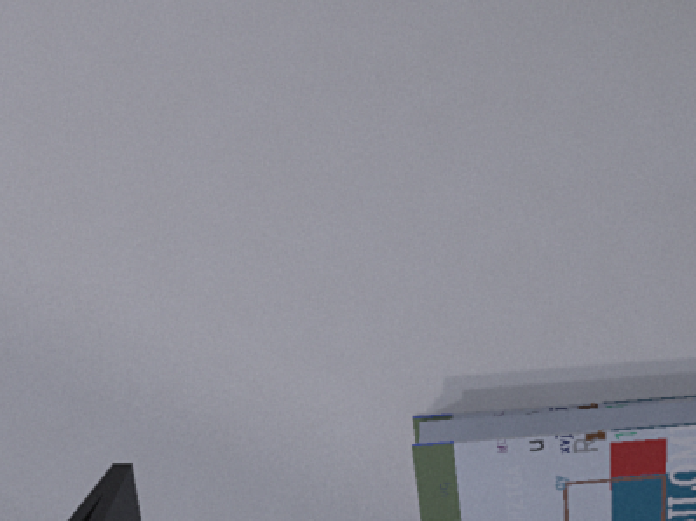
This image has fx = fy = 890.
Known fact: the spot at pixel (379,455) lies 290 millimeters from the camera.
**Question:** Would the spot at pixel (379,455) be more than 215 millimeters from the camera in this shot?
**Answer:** Yes.

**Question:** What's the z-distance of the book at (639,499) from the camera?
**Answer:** 272 millimeters.

